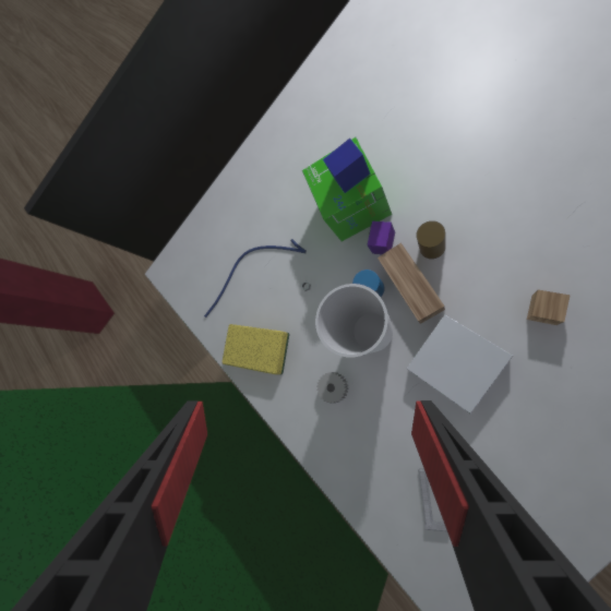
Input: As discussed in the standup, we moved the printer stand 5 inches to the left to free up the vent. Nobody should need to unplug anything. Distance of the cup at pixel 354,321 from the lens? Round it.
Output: about 18 inches
